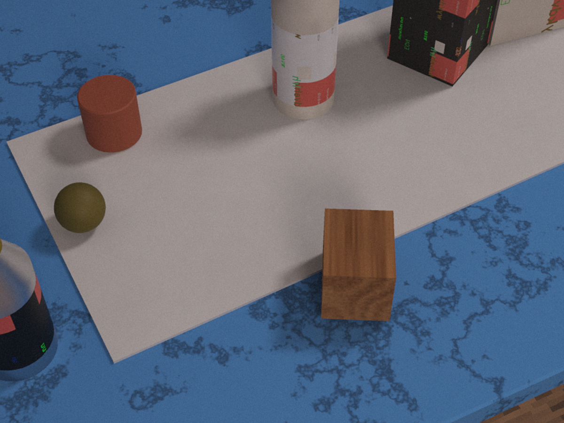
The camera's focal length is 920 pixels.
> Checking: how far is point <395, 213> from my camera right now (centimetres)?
approx. 73.9cm
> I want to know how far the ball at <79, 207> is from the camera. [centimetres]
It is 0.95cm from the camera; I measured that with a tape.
It looks closer to 69.8cm, so I'd double-check that 0.95cm.
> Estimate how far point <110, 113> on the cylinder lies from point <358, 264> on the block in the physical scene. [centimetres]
approx. 25.2cm
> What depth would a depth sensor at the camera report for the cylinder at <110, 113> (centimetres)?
approx. 74.9cm
